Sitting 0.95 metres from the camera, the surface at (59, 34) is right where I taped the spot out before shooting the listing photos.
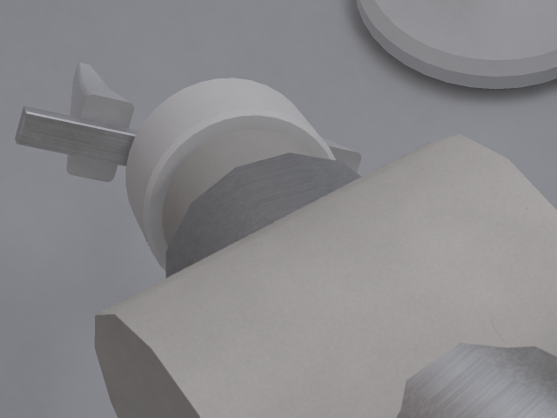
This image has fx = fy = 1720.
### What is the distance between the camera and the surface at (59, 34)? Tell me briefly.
Based on your figure, 0.95 metres.

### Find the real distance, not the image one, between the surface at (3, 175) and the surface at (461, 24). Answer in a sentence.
It comes to 0.255 metres.

